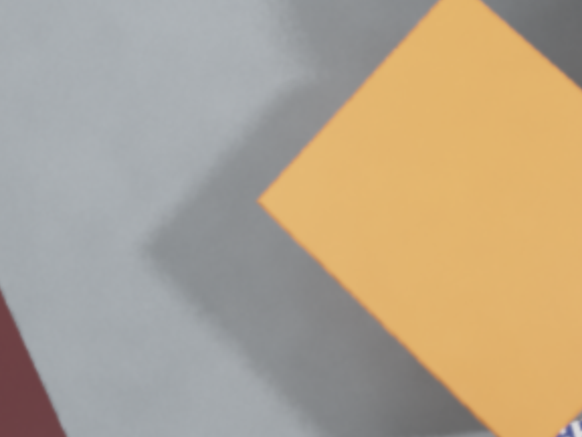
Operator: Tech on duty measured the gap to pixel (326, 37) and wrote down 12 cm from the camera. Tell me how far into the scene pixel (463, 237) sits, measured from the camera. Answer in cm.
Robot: 8 cm
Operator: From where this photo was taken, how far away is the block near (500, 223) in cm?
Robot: 7.9 cm
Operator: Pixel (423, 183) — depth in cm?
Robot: 8.3 cm
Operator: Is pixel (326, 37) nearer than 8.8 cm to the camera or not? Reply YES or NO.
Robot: NO
